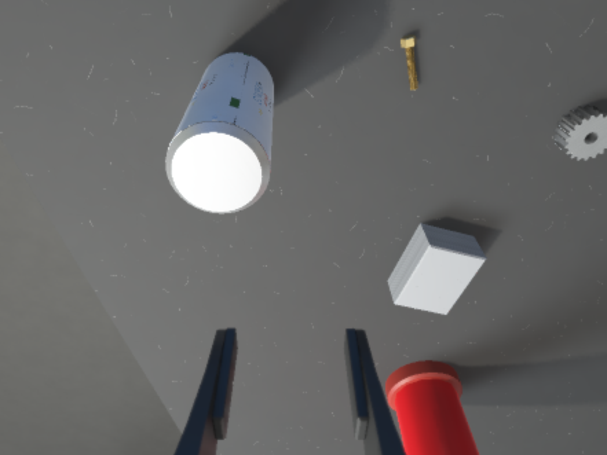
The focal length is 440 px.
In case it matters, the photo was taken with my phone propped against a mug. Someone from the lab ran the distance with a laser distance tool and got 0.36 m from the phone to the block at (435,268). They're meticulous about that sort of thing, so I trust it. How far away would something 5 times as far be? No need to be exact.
1.8 m
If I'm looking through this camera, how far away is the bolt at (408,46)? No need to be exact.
around 0.28 m
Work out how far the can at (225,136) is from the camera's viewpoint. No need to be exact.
around 0.19 m
